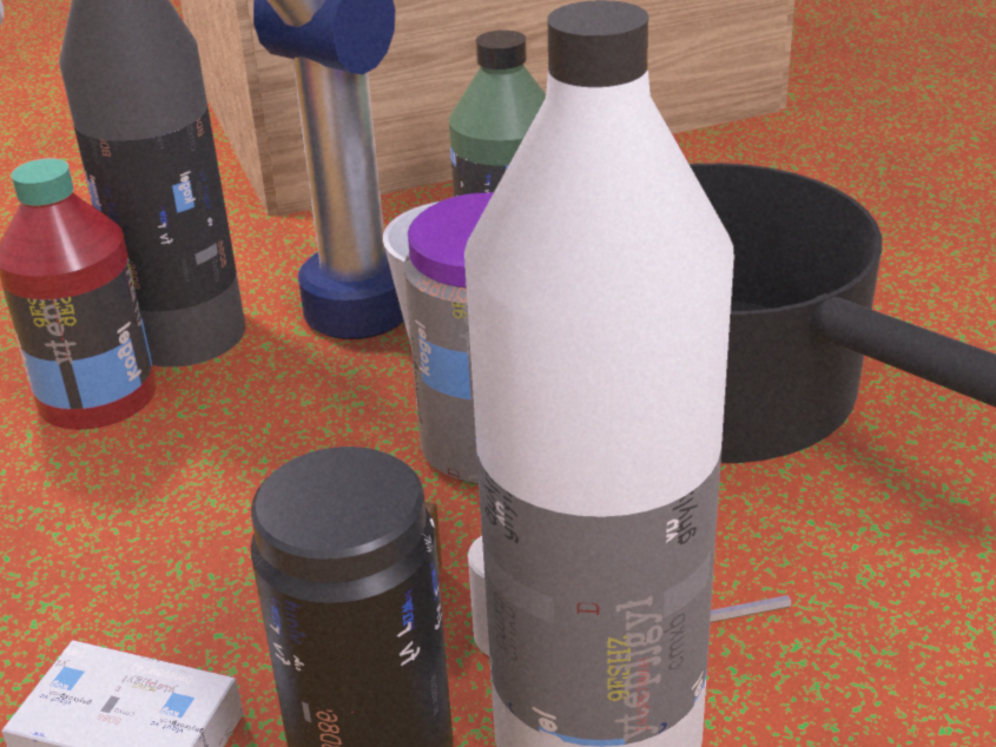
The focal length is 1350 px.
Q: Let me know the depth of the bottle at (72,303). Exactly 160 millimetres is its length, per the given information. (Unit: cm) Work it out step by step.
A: True size ≈ 16.0 cm (your figure)
Opposite edges: (37, 161), (103, 426)
Size in the image = √((103 − 37)² + (426 − 161)²) = 273 px
Depth = focal length × true size ÷ size in the image = 1350 × 16.0 ÷ 273 = 79.1 cm
